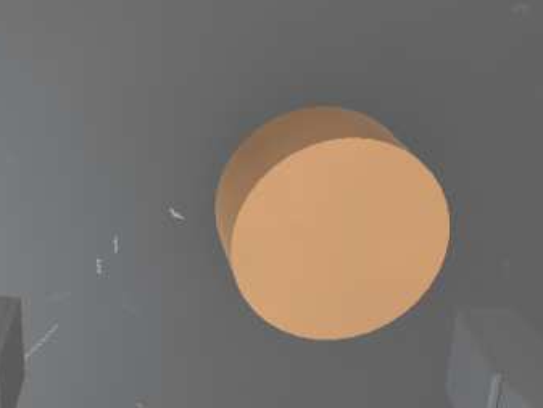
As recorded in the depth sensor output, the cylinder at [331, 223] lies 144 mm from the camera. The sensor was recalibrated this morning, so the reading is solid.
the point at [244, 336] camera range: 169 mm
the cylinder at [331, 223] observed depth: 144 mm
